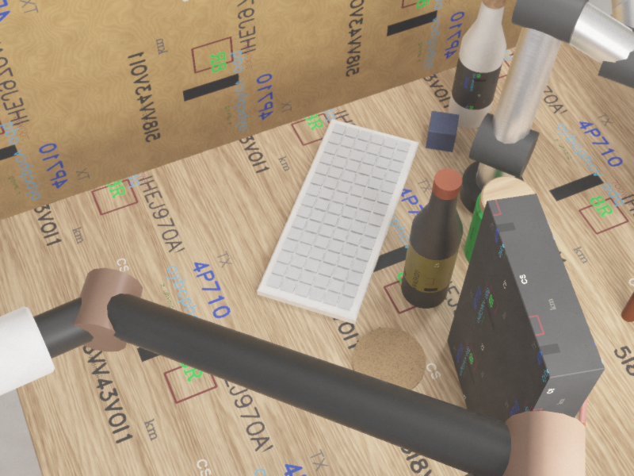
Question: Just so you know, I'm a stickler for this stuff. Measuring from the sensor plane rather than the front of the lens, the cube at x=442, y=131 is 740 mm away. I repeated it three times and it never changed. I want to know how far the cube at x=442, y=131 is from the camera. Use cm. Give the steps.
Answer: Depth ~ 74.0 cm (your figure)
There's nothing to calculate: the depth is 74.0 cm.
